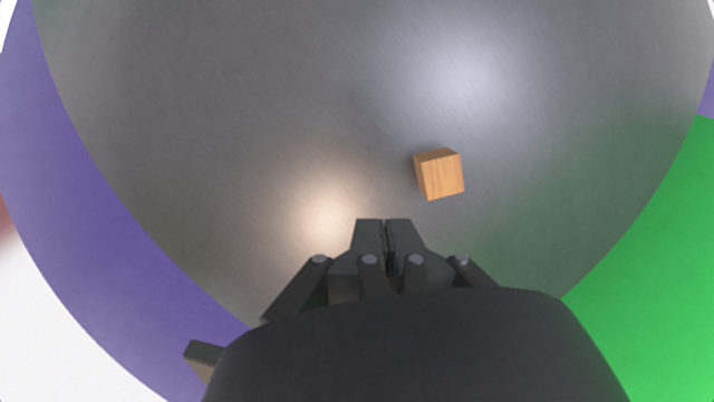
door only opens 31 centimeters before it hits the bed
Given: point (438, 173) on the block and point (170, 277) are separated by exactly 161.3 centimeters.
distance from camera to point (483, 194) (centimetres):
17
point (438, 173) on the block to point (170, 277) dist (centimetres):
161.3
